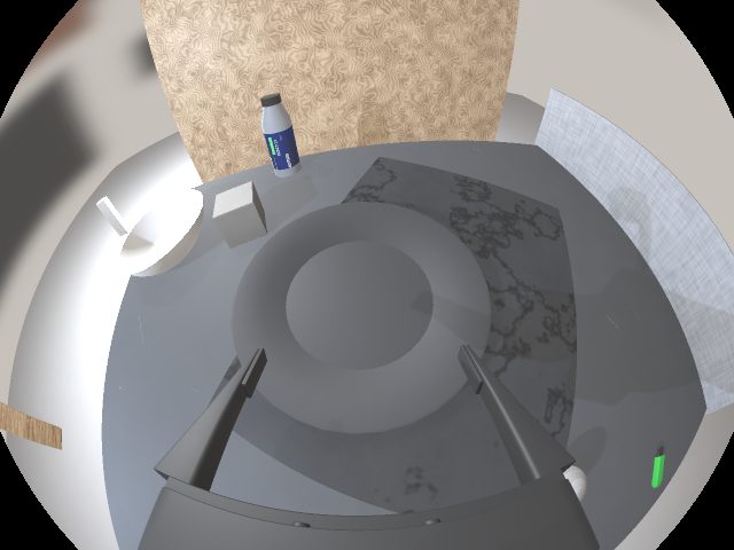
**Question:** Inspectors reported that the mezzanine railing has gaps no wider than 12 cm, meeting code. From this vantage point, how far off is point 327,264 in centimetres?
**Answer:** 25.4 cm

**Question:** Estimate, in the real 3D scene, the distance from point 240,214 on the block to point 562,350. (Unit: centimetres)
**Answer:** 37.5 cm

